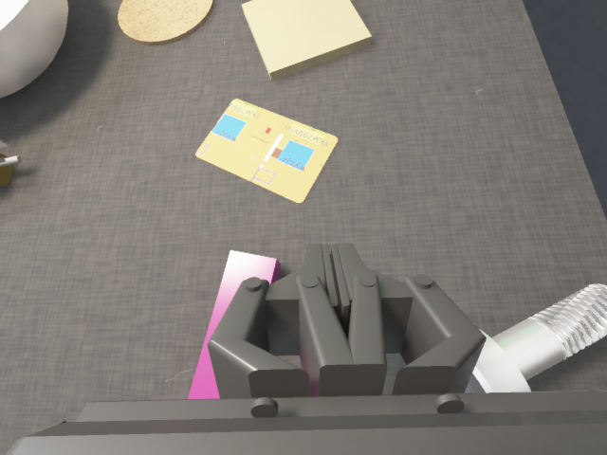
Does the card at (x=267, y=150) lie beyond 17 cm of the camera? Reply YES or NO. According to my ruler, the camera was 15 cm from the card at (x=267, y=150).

NO

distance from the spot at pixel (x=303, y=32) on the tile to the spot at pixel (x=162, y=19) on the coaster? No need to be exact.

approx. 9 cm

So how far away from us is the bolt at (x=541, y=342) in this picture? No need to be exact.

approx. 9 cm

